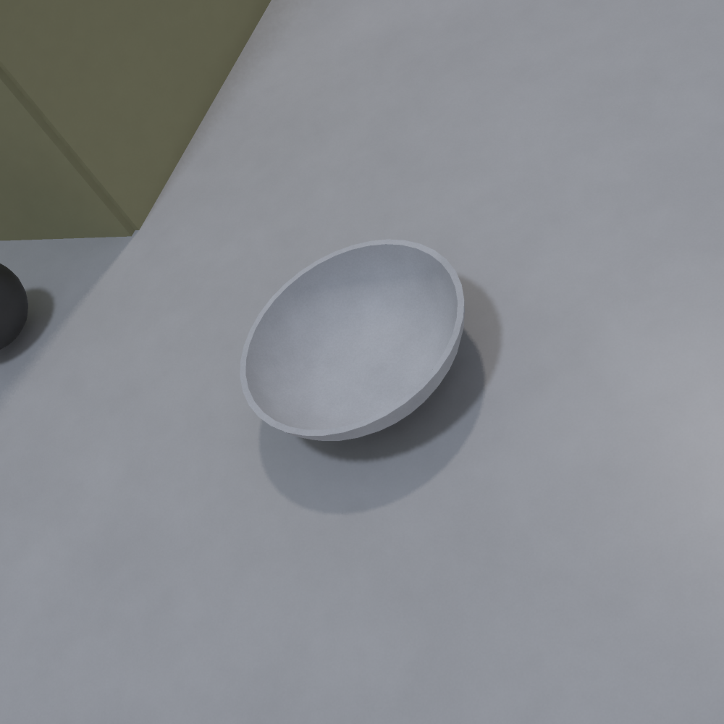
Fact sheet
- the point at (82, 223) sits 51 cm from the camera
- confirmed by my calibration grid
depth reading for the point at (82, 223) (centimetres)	51
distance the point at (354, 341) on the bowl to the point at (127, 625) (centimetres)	12.8
